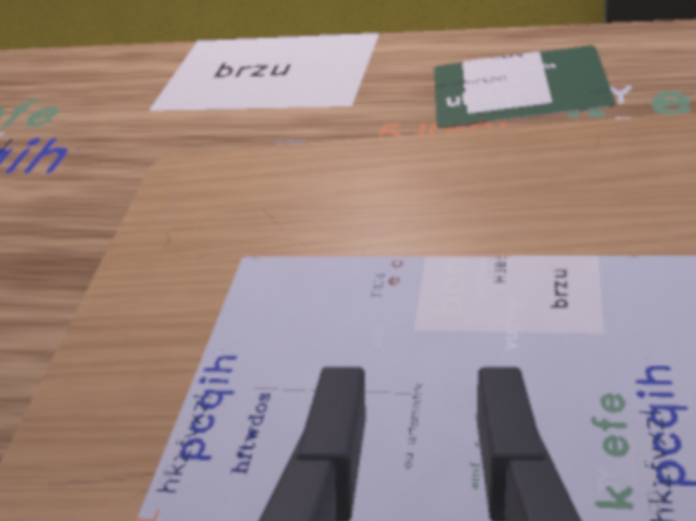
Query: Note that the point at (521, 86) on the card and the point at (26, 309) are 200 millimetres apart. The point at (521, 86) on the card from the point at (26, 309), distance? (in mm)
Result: 200 millimetres
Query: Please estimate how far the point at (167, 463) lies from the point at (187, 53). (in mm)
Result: 221 millimetres
